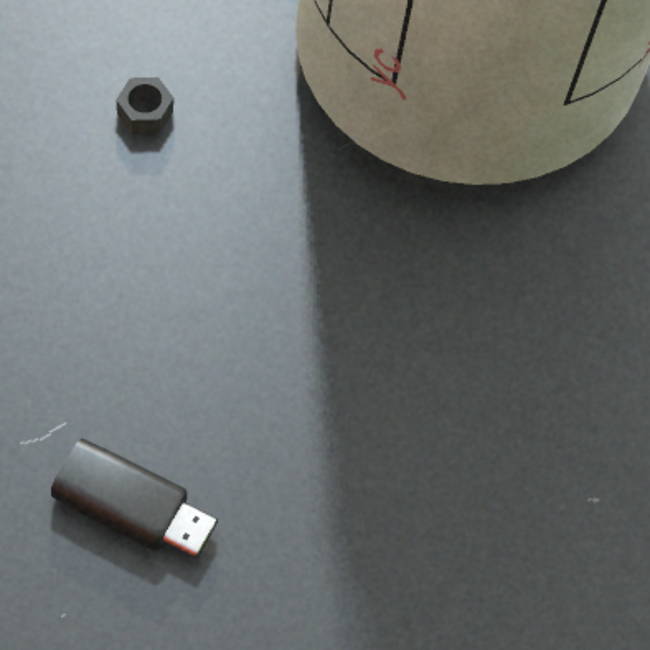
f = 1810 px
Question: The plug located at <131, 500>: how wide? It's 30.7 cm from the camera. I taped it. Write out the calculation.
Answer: Depth = 30.7 cm, as given
Edges: (121, 531), (150, 472)
Size in pixels = sqrt((150 - 121)**2 + (531 - 472)**2) = 66 px
Physical size = depth * size in pixels / focal length = 30.7 * 66 / 1810 = 1.1 cm
